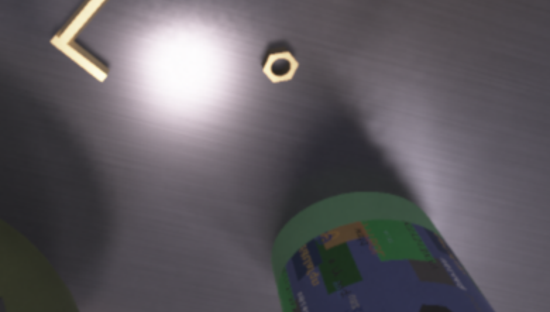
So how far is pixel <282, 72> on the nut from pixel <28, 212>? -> 0.12 m.
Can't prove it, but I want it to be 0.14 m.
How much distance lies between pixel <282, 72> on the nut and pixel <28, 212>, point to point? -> 0.12 m.
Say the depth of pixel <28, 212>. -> 0.17 m.
